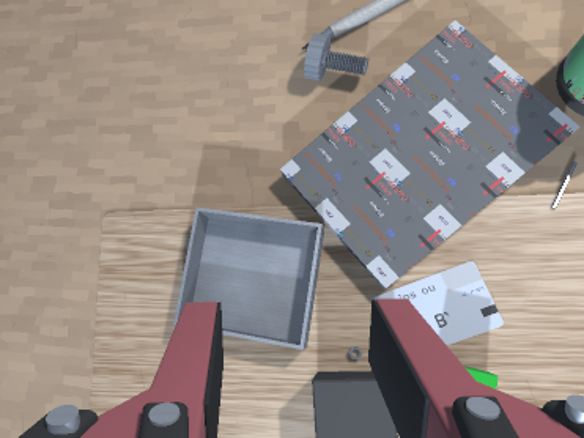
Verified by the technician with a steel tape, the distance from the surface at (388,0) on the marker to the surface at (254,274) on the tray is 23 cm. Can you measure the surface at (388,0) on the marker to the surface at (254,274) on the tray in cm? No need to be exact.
23 cm
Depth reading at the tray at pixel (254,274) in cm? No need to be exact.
roughly 35 cm
